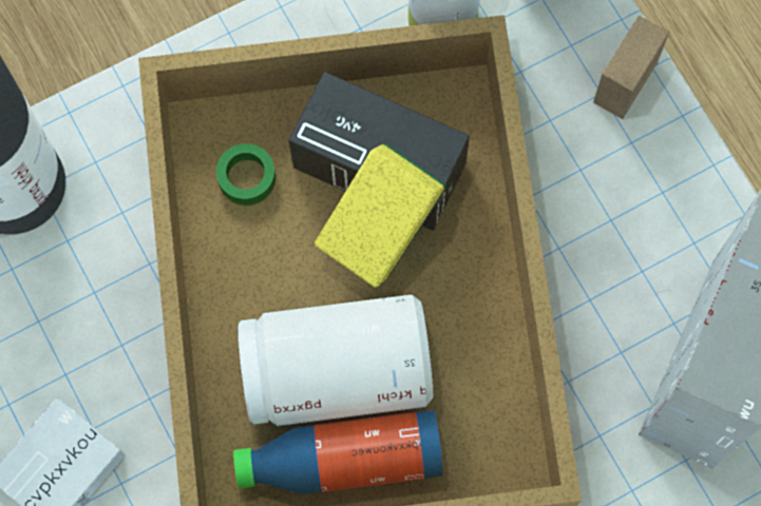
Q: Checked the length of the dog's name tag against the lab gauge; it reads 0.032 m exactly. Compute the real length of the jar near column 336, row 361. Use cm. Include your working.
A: Distance ≈ 132.9 cm
Edge pixels: (242, 373), (428, 349)
Apparent size = √((428 - 242)² + (373 - 349)²) = 188 px
Focal length ≈ 1740 px
Actual size = distance × apparent size / focal length = 132.9 × 188 / 1740 = 14.4 cm
